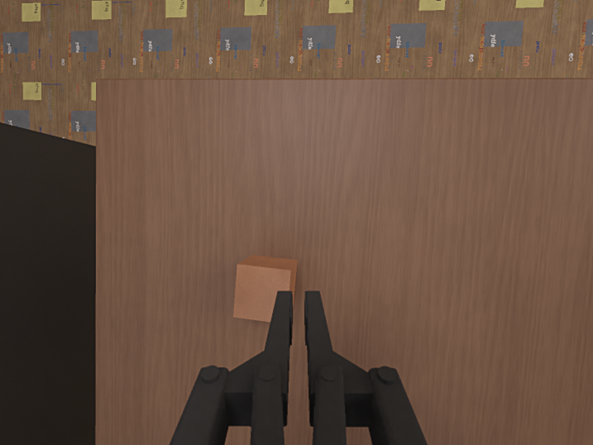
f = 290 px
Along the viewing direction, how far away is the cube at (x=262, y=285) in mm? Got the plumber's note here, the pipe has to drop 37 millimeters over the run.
208
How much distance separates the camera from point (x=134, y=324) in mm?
266
